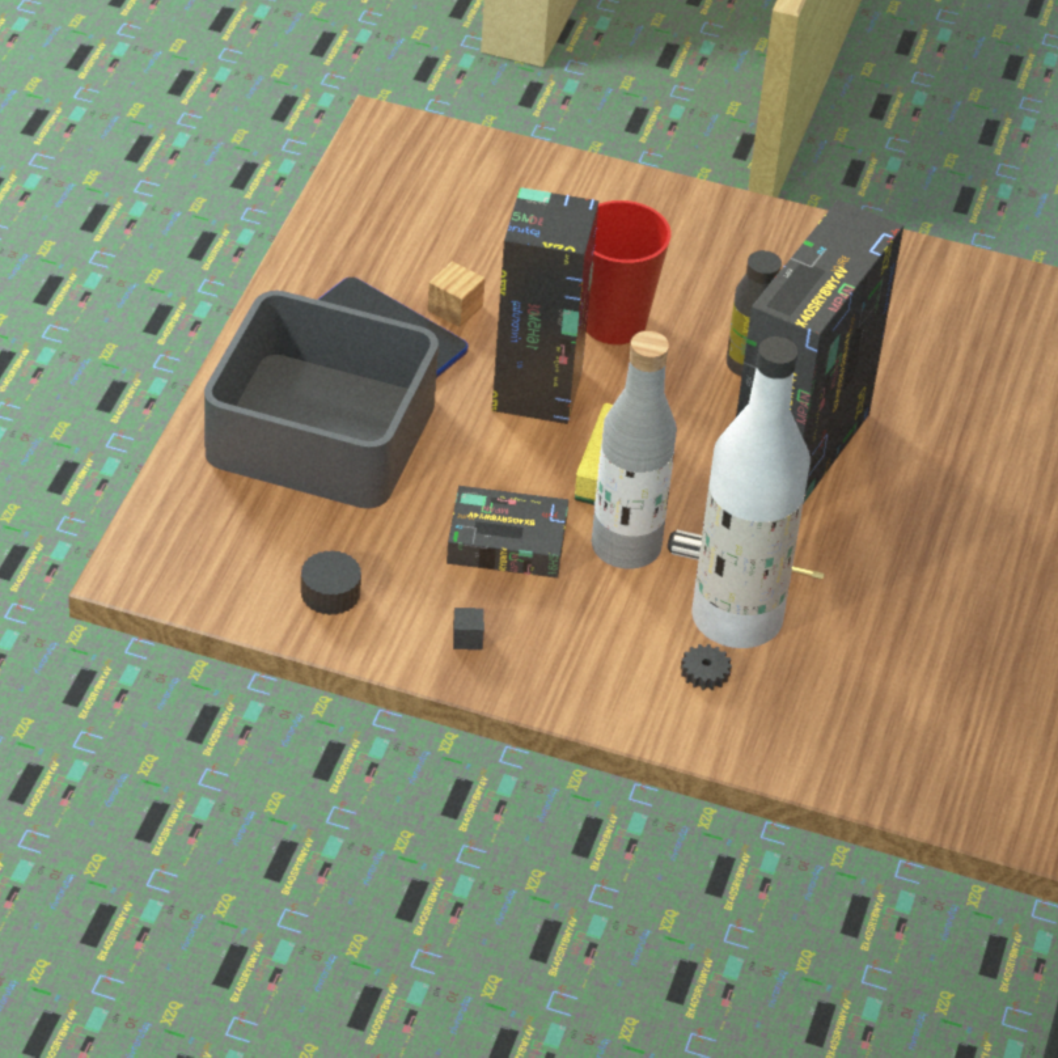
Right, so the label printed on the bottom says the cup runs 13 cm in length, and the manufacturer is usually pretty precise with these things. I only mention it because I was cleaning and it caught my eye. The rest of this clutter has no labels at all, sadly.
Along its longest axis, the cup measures 13 cm.
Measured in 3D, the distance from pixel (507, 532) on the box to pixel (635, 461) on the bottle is 14 cm.
